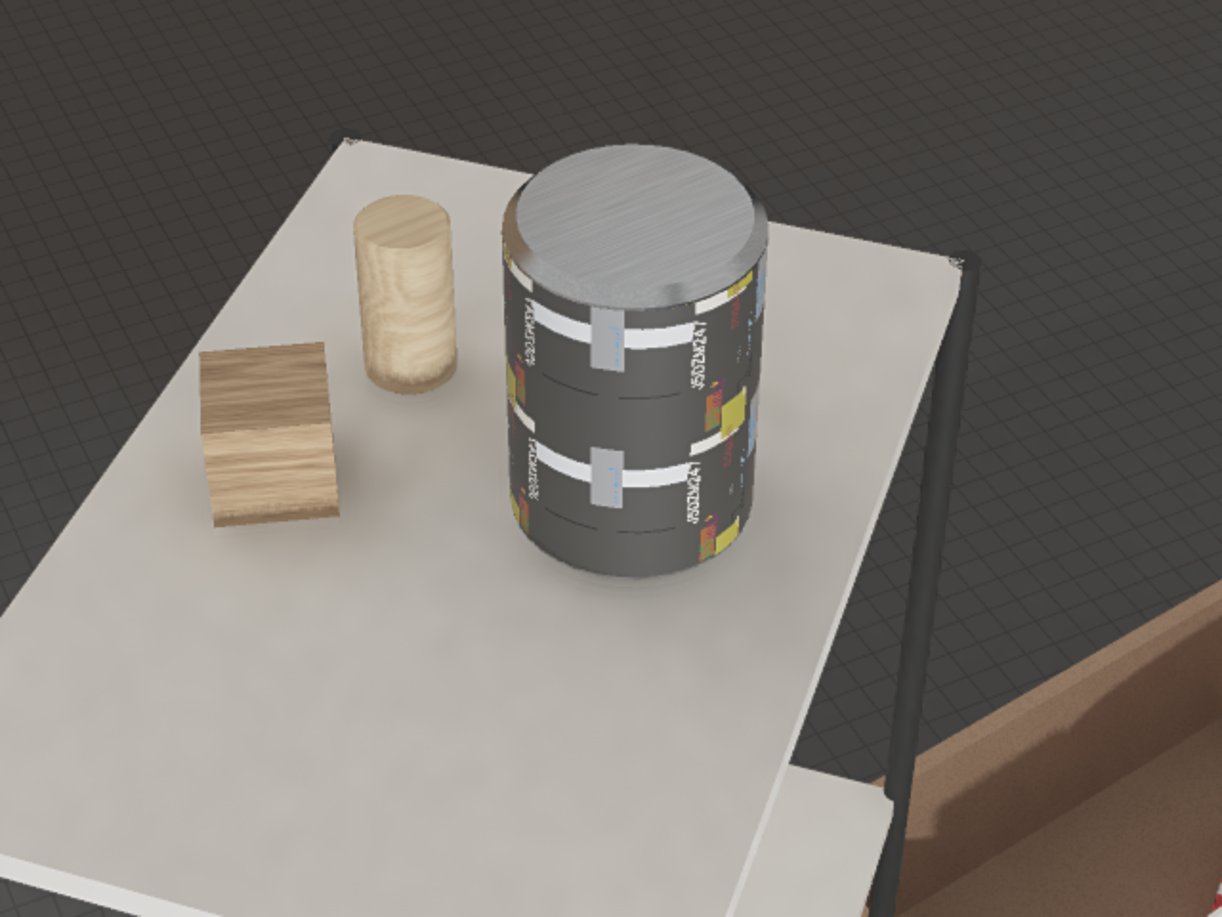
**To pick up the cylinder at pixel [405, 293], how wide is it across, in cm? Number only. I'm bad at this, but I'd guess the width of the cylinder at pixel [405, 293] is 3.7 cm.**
2.9

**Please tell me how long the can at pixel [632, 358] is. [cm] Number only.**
12.6

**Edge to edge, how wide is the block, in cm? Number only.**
3.7

